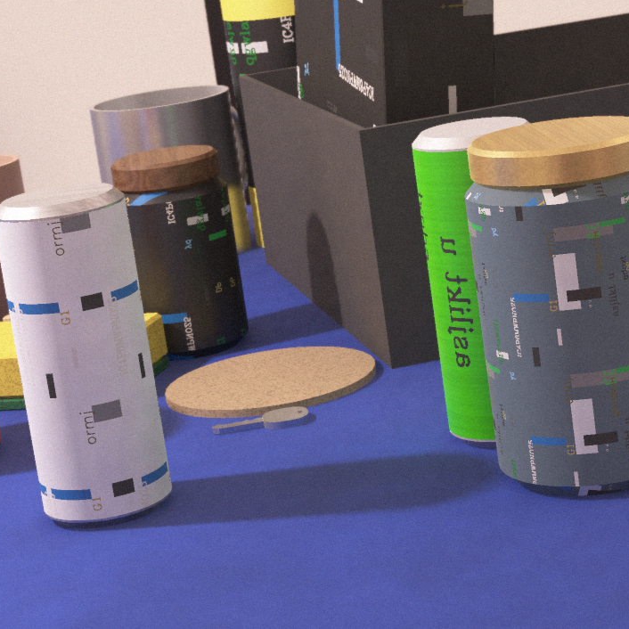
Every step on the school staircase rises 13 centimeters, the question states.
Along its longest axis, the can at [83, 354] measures 13.9 centimeters.
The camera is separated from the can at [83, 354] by 80.6 centimeters.
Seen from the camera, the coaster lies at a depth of 99.3 centimeters.
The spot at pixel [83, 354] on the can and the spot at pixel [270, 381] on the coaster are 19.8 centimeters apart.
